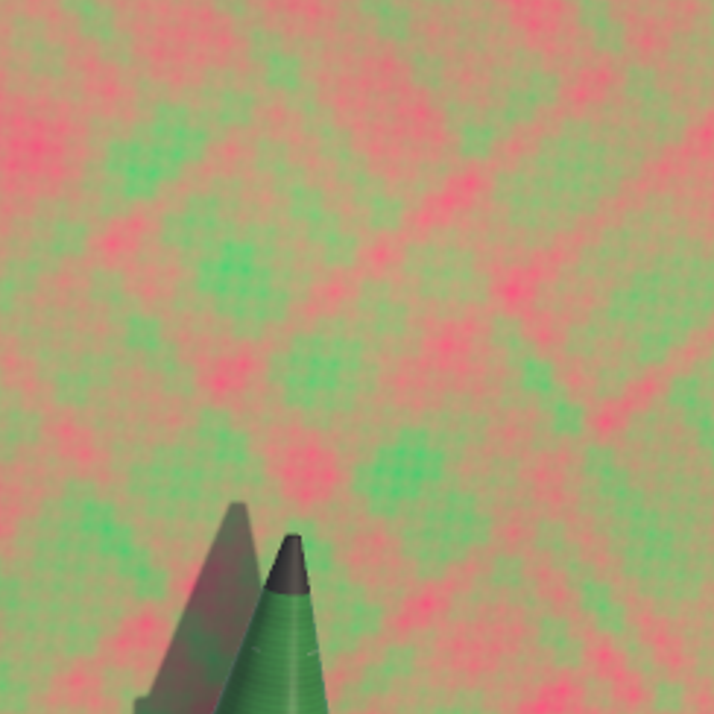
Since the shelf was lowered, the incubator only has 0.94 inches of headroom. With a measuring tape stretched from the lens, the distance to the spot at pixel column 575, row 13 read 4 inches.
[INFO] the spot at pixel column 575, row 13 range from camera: 4 inches
